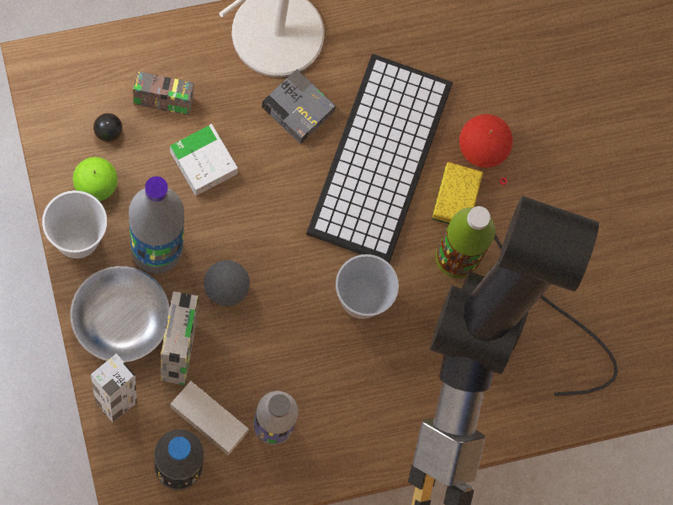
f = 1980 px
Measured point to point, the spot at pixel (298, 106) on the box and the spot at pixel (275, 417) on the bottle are 0.5 metres apart.
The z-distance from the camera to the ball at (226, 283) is 2.82 metres.
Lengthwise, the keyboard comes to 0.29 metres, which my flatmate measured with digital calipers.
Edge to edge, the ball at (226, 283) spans 0.06 metres.
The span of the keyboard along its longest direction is 0.29 metres.
